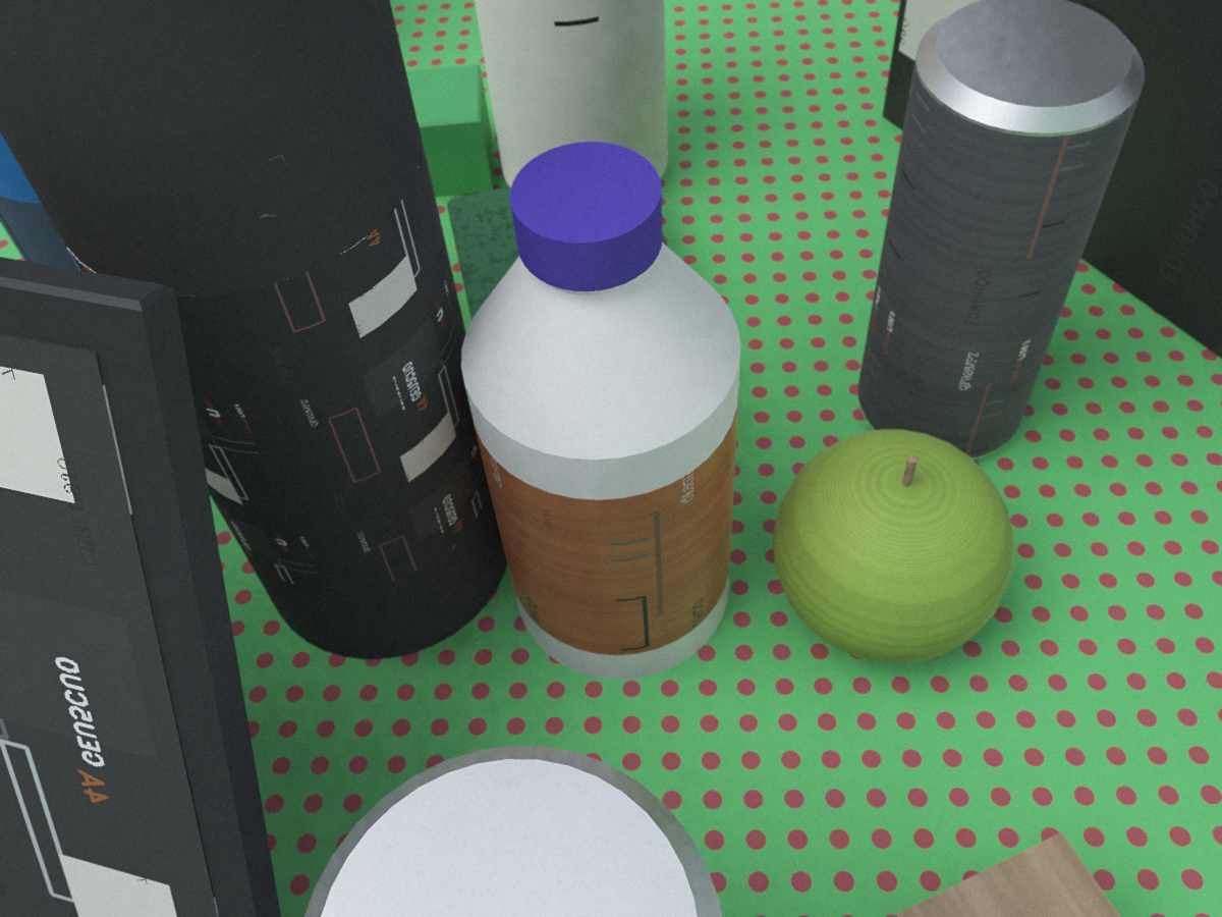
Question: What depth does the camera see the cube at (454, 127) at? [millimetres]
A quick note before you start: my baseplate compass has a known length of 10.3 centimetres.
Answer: 434

